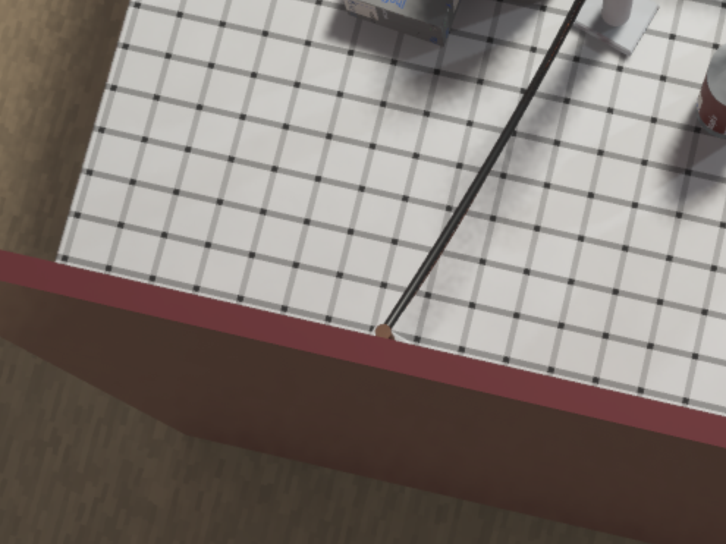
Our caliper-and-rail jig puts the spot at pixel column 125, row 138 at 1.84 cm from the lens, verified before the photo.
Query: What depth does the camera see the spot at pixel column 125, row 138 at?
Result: About 1.84 m, going by the photo. Is 1.84 cm a typo?
